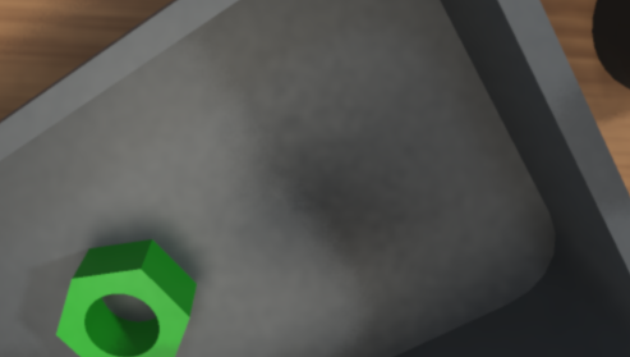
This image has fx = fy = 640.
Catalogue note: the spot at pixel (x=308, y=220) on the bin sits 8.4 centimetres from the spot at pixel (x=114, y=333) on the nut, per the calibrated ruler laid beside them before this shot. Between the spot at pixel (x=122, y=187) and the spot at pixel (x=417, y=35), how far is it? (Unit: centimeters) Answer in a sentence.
It comes to 11.1 centimeters.

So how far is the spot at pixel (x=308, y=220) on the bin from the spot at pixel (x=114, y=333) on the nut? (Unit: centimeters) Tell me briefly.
8.4 centimeters

